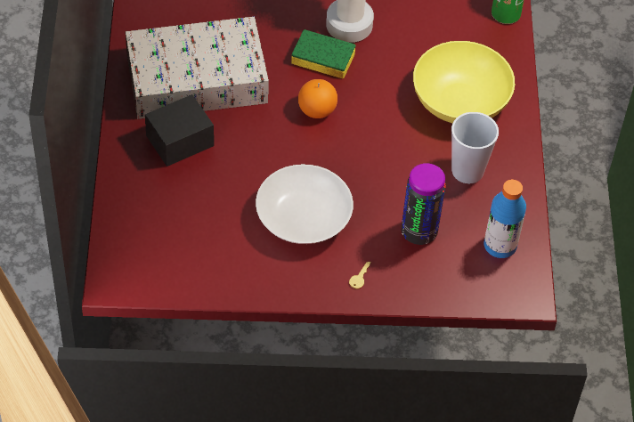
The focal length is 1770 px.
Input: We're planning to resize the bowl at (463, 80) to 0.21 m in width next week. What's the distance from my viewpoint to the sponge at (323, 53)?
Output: The z-distance from the camera to the sponge at (323, 53) is 3.07 m.
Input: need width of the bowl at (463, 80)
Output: The physical width of the bowl at (463, 80) comes out to 0.17 m.
